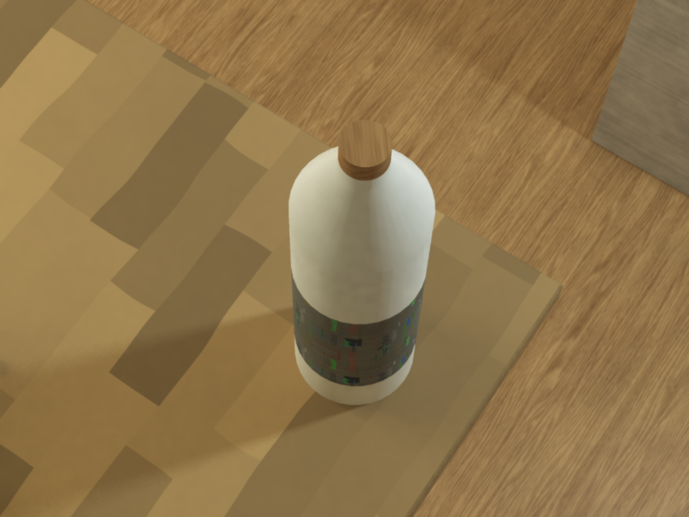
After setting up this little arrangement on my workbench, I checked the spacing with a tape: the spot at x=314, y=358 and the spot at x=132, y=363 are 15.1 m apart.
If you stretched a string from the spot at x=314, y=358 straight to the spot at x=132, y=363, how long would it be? I think there's been a mix-up: it looks like 15.1 cm, not 15.1 m.
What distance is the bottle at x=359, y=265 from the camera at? 88.3 cm
